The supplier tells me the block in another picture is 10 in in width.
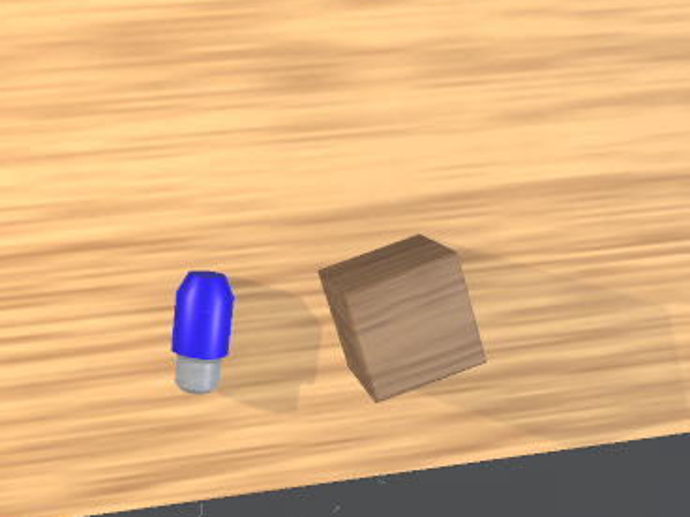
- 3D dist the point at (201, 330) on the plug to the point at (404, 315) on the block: 2.6 in
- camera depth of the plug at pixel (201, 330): 10.7 in
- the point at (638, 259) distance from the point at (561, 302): 1.3 in
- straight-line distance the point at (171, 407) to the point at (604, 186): 7 in
